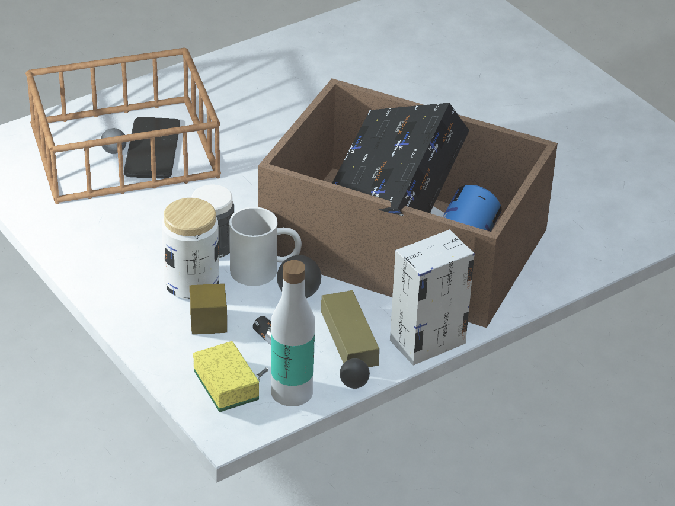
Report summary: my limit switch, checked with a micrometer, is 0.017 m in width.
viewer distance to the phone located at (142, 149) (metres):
3.02
